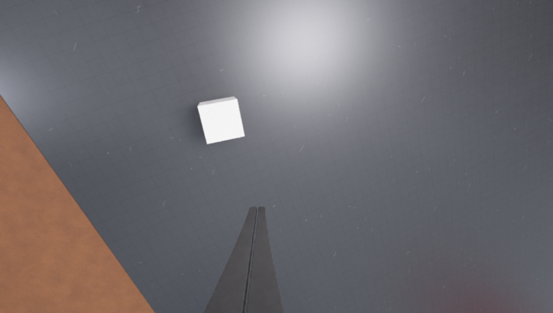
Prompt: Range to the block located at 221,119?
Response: ~0.278 metres.

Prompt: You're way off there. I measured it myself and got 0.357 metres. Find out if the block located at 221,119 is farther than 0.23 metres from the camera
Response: Yep.

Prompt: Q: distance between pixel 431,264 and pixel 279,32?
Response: ~0.658 metres.

